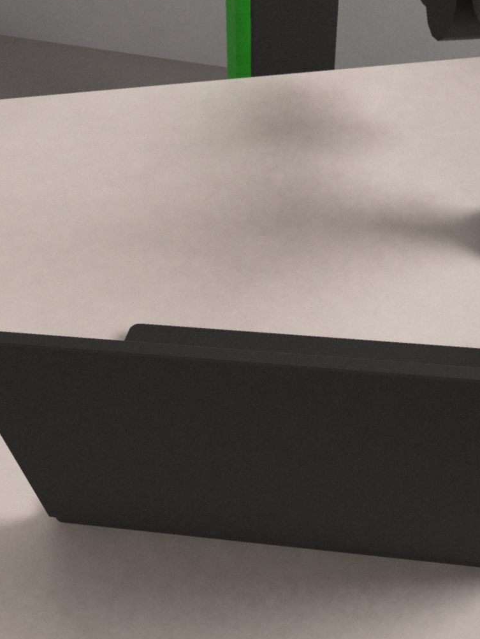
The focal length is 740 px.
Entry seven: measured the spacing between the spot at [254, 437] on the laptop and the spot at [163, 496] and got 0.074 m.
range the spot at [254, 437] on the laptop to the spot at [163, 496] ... 0.074 m
